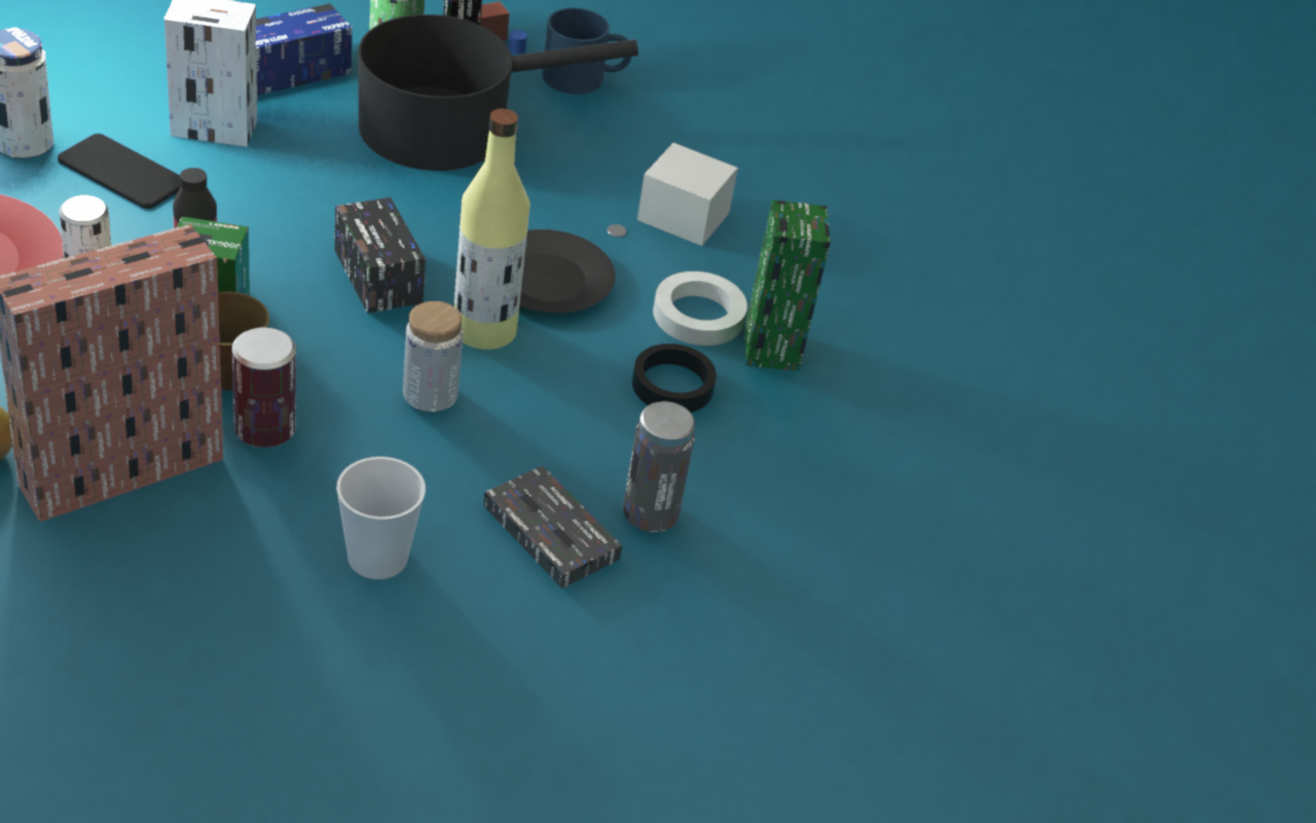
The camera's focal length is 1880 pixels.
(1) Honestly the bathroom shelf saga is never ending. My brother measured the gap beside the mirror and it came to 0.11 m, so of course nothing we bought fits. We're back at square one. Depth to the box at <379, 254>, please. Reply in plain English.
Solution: Depth: 2.2 m.
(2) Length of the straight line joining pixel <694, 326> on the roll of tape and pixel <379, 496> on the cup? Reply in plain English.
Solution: The distance is about 0.5 m.
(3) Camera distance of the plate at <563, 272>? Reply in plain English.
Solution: The plate at <563, 272> sits about 2.3 m away.
